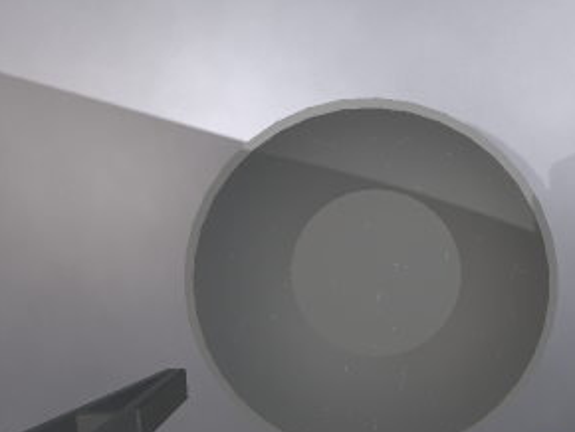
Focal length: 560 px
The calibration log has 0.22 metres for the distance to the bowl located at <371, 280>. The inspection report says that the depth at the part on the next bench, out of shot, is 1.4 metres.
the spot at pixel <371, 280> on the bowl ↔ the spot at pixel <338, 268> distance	0.014 metres
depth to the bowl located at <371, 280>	0.22 metres
